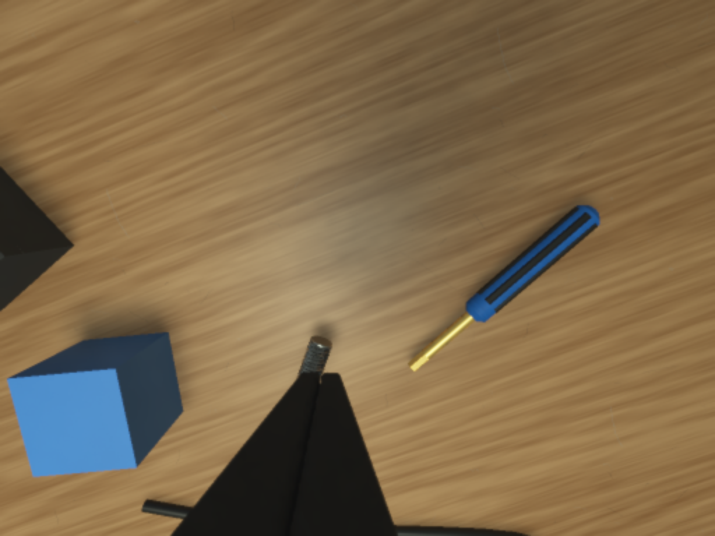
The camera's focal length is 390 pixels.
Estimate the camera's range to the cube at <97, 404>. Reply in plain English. The cube at <97, 404> is at a depth of 6.4 inches.
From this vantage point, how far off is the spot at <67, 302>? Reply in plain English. Measured from the camera, the spot at <67, 302> is 7.9 inches away.
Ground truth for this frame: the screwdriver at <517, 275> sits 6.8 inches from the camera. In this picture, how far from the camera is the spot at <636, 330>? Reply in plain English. The z-distance from the camera to the spot at <636, 330> is 7.5 inches.
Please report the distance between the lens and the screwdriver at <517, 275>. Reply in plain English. The distance from the camera to the screwdriver at <517, 275> is 6.8 inches.
